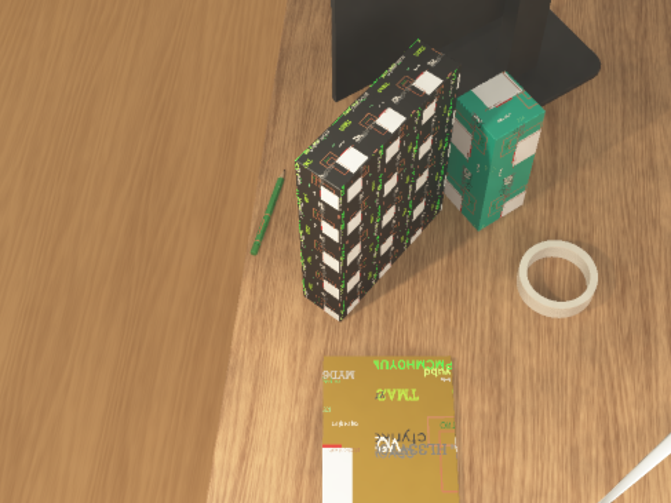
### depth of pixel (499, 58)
About 1.49 m.

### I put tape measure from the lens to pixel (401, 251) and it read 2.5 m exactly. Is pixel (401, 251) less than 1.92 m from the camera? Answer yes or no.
No.

